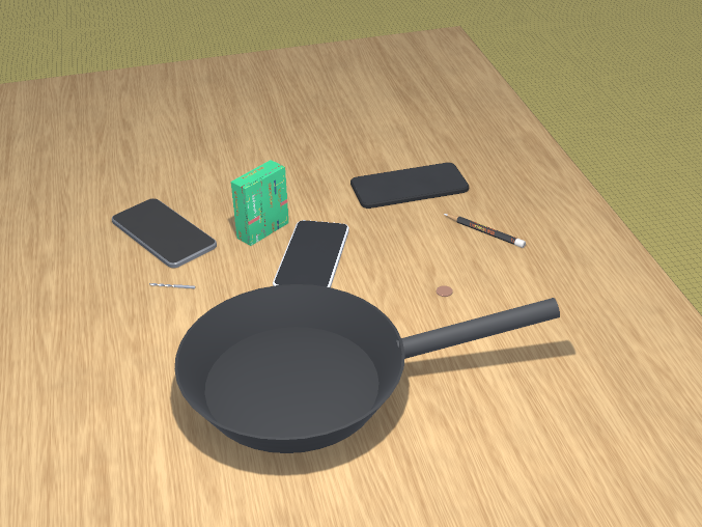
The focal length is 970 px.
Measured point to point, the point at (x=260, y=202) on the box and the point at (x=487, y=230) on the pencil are 29.2 cm apart.
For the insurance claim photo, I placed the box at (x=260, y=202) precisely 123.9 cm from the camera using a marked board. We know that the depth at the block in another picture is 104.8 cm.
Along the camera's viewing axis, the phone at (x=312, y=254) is 122.8 cm out.
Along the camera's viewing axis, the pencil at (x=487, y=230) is 126.4 cm out.
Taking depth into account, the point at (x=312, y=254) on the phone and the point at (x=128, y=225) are 26 cm apart.
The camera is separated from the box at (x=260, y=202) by 123.9 cm.
